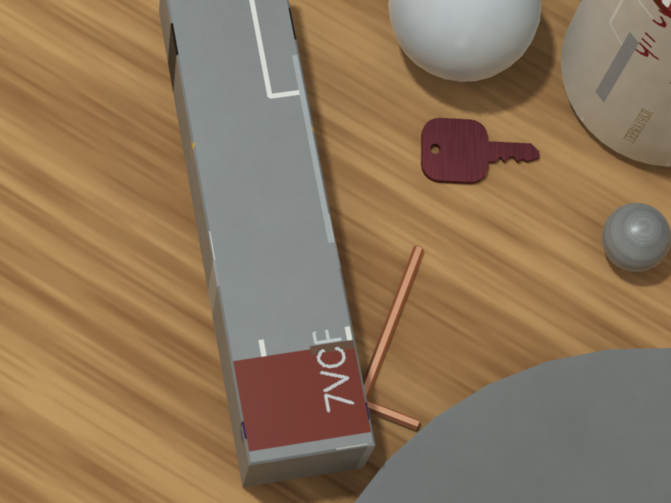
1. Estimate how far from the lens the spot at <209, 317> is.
30.9 in
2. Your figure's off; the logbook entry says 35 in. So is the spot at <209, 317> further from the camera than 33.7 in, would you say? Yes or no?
yes
